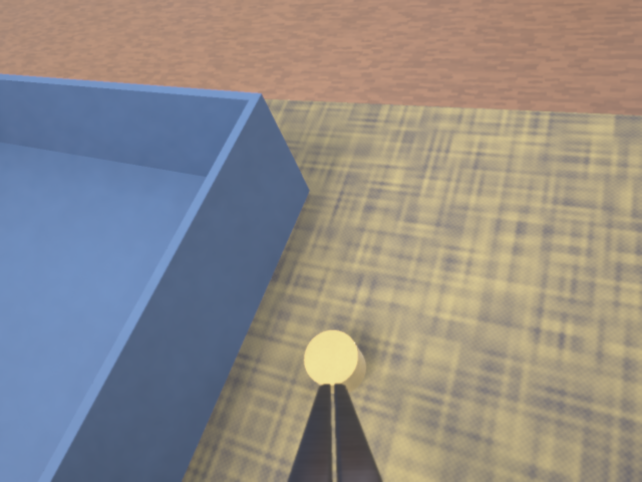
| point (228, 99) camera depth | 19.6 cm |
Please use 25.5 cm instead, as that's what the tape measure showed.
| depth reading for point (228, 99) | 25.5 cm |
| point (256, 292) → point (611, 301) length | 19.3 cm |
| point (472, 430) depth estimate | 22.4 cm |
